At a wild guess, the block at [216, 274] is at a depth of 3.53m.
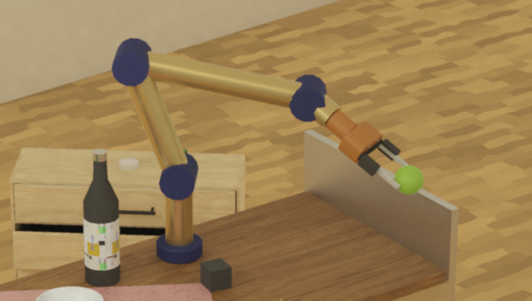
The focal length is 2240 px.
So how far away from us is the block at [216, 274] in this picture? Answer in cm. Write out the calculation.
Real size ~ 7.1 cm
Edge pixels: (200, 278), (231, 271)
Size in the image = sqrt((231 - 200)**2 + (278 - 271)**2) = 32 px
Distance = focal length * real size / size in the image = 2240 * 7.1 / 32 = 497.0 cm
